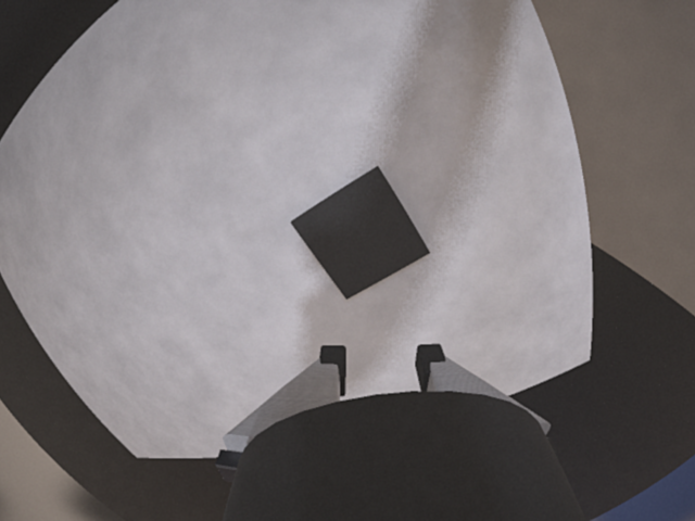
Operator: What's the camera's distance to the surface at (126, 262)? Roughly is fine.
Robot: 37 cm
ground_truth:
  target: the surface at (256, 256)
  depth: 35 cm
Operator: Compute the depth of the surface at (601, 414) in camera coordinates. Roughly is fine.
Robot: 134 cm
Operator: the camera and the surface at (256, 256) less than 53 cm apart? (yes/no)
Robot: yes
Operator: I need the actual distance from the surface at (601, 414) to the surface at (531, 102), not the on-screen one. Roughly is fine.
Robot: 199 cm
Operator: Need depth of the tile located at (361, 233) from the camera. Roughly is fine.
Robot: 33 cm
